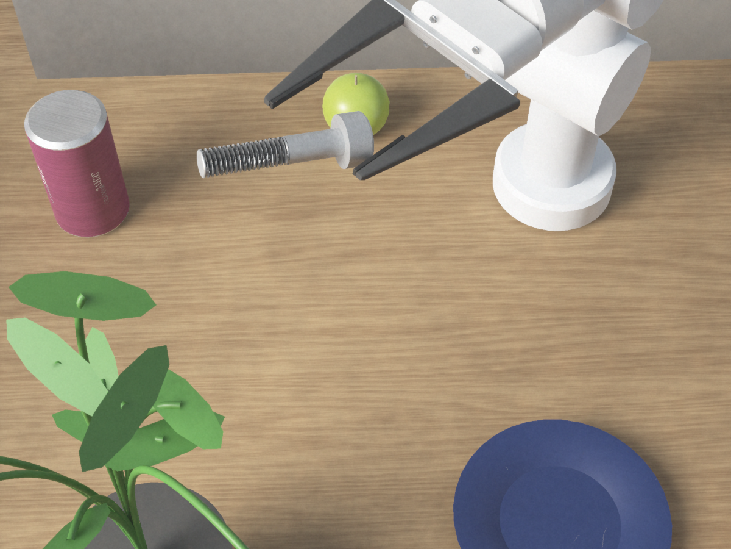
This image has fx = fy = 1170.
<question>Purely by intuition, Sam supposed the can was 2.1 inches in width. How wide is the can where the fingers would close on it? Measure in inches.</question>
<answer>Around 2.5 inches across.</answer>
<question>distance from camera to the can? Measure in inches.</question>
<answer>Somewhere near 37.1 inches.</answer>
